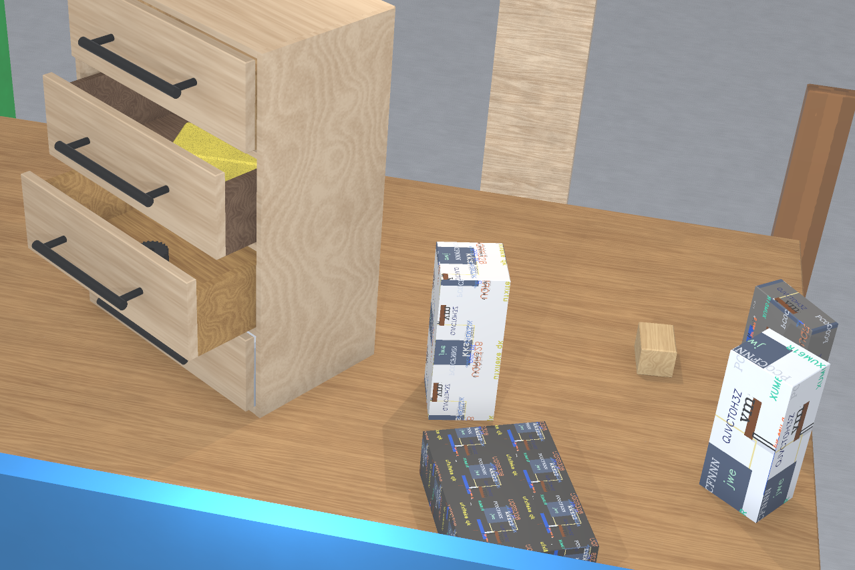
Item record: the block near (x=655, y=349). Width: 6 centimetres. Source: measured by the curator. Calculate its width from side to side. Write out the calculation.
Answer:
True size = 6.0 cm (as stated)
There's nothing to calculate: the width is 6.0 cm.
